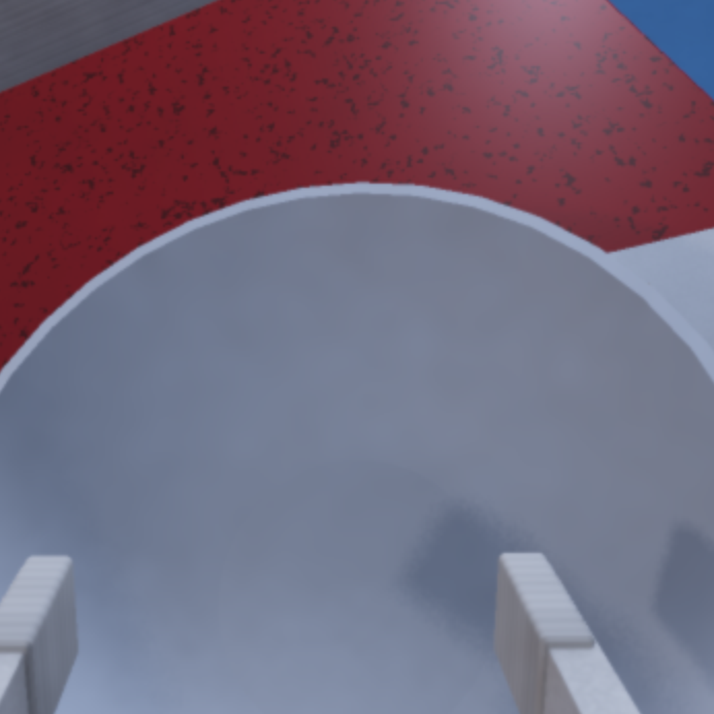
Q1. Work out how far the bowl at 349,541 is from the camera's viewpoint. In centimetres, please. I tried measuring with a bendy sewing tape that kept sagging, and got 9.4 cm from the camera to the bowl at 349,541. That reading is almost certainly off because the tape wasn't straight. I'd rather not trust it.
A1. Approx. 19.4cm

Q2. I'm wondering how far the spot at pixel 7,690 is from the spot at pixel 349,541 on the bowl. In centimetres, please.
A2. Approx. 11cm

